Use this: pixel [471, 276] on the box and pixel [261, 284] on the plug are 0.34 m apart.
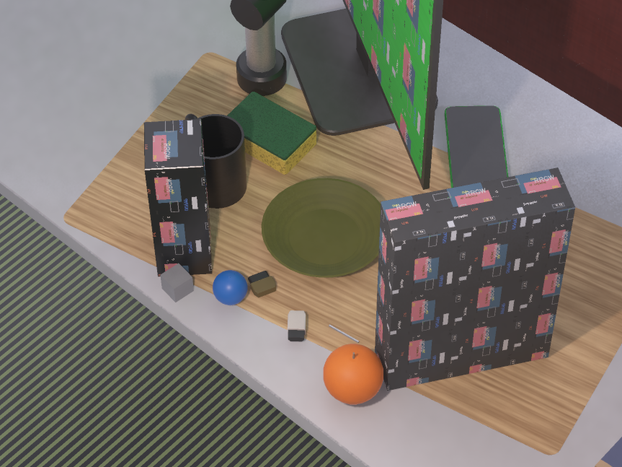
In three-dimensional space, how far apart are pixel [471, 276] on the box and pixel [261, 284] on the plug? 0.34 m
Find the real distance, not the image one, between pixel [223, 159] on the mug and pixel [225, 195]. 0.07 m
